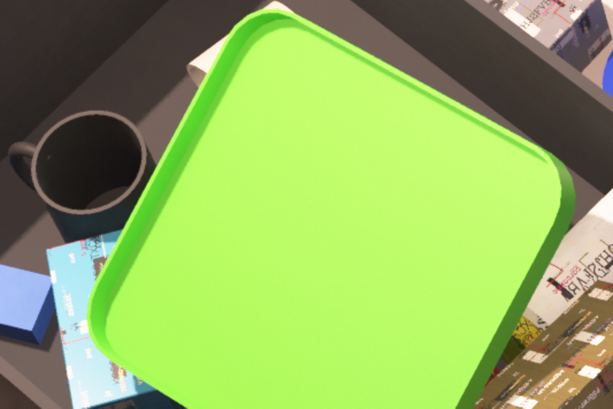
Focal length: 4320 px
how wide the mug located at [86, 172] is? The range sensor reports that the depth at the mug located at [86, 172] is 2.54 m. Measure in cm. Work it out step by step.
Distance from the camera ≈ 254.0 cm (given)
Opposite edges: (41, 200), (146, 147)
Span in the image = √((146 - 41)² + (200 - 147)²) = 118 px
True span = distance from the camera × span in the image / focal length = 254.0 × 118 / 4320 = 6.9 cm
